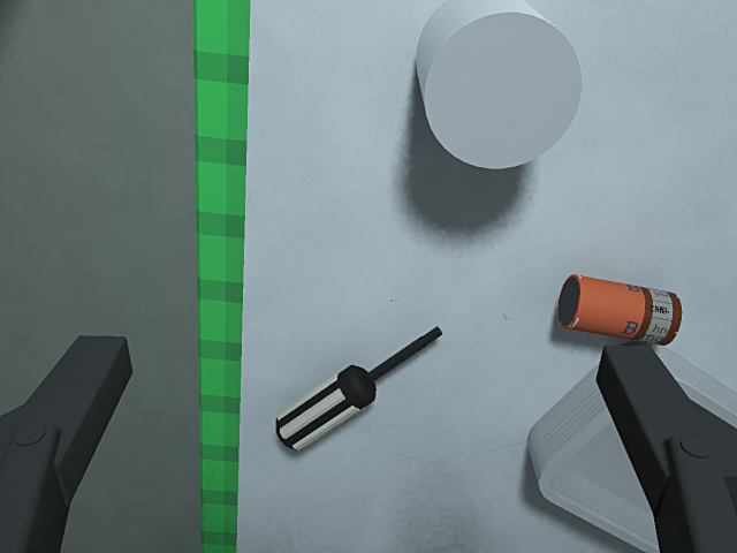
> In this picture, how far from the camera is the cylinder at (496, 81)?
23.3 cm
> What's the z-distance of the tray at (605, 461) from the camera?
39.3 cm
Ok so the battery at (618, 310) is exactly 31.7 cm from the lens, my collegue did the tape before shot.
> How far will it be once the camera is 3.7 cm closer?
28 cm
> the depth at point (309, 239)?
32.8 cm
